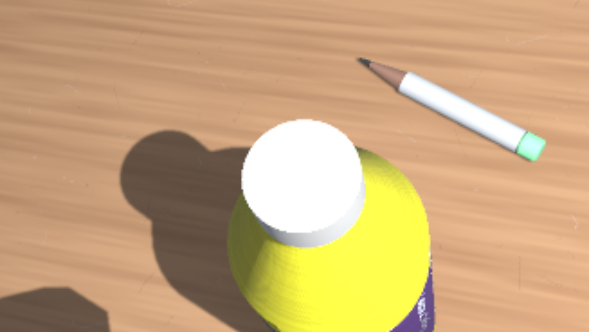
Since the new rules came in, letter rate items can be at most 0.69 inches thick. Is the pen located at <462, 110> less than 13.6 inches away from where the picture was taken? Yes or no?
No
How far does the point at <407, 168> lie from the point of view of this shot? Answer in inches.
16.4 inches or so.
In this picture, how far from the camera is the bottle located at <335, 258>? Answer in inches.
10 inches or so.
